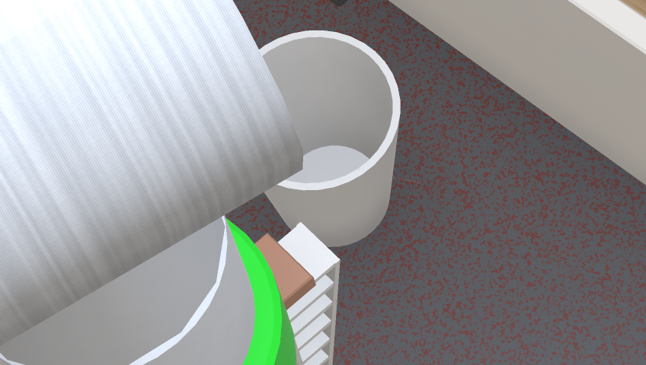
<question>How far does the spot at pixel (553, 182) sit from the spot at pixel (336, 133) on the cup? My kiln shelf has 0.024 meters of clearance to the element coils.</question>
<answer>It's about 0.095 meters.</answer>
